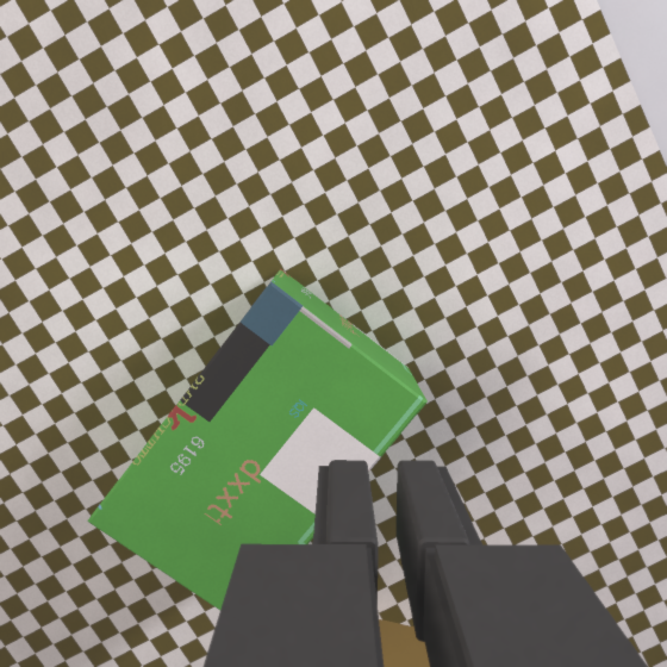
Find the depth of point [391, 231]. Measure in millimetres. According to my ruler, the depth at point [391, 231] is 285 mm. The camera is 285 mm from point [391, 231].
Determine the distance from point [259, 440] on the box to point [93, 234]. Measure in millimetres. 127 mm
